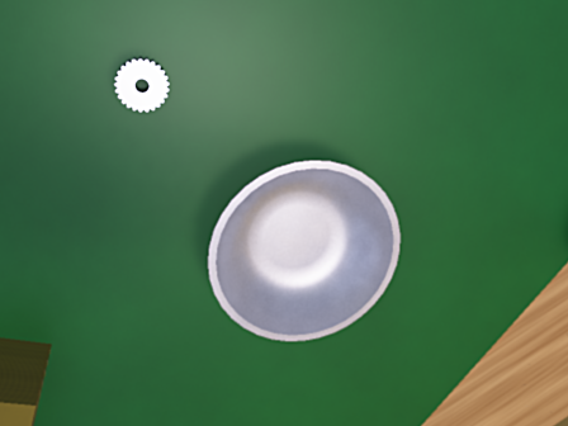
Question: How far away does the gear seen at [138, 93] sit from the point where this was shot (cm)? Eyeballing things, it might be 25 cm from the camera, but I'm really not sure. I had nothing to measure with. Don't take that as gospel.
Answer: 21.1 cm

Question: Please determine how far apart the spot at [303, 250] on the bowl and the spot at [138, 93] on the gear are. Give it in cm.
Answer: 10.3 cm

